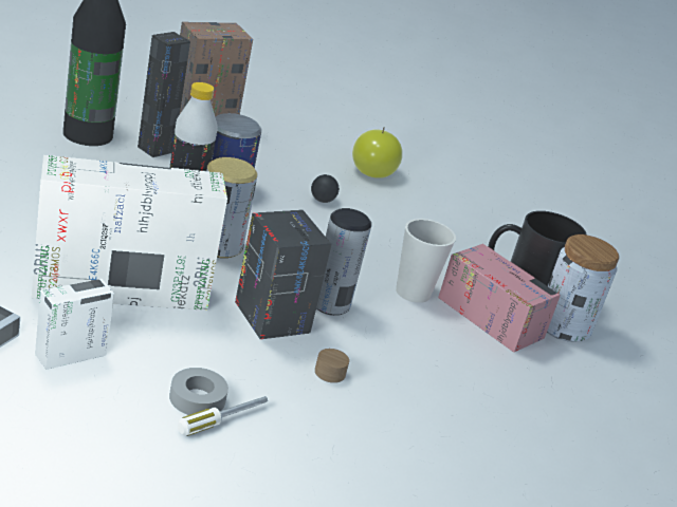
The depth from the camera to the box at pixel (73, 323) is 4 feet.
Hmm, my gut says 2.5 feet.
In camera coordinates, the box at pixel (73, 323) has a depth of 4 feet.
